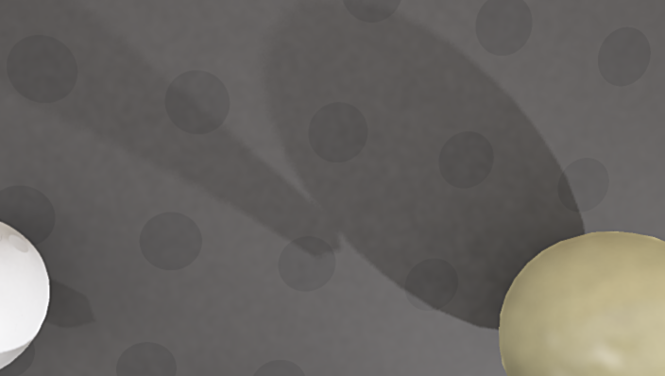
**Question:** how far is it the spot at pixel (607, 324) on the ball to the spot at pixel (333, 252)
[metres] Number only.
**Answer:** 0.051

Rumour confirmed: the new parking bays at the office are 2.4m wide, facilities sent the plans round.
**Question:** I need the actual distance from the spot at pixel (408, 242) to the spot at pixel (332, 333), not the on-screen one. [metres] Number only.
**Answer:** 0.026

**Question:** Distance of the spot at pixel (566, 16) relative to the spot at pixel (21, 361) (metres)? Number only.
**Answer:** 0.13

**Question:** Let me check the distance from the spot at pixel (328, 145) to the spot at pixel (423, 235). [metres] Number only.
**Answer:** 0.029

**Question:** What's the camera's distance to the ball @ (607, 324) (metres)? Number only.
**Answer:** 0.094

